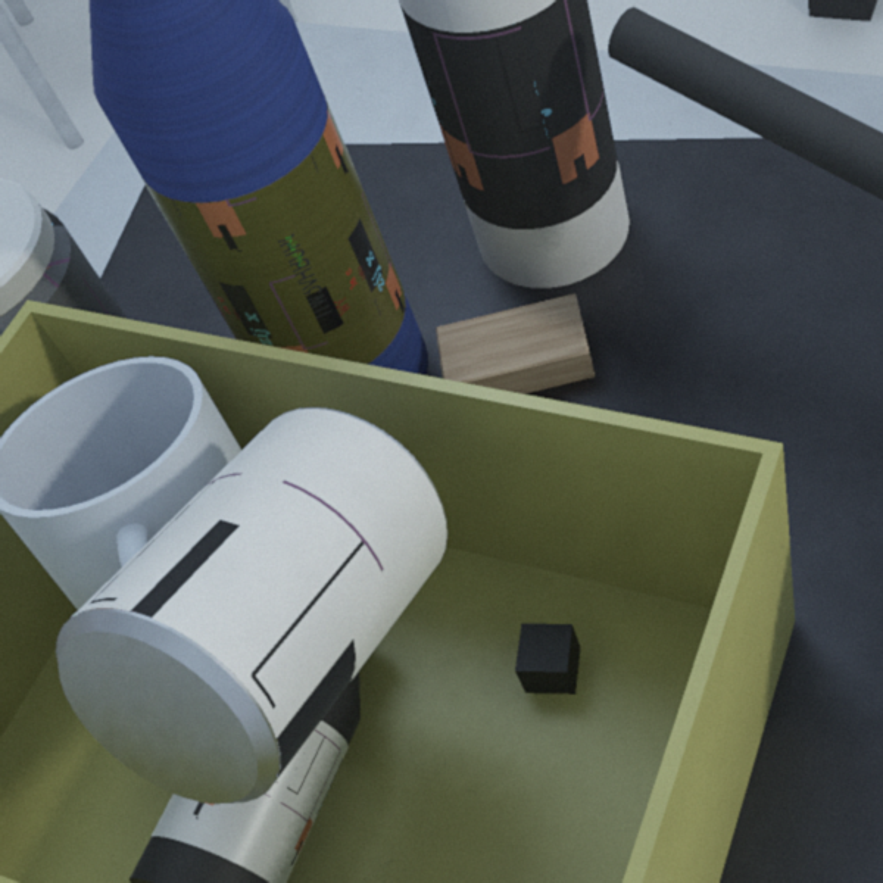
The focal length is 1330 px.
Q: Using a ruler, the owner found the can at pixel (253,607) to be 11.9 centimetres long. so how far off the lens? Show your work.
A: Real size = 11.9 cm (from the question)
Edge pixels: (116, 757), (414, 458)
Size in the image = √((414 - 116)² + (757 - 458)²) = 422 px
Distance = focal length × real size / size in the image = 1330 × 11.9 / 422 = 37.5 cm
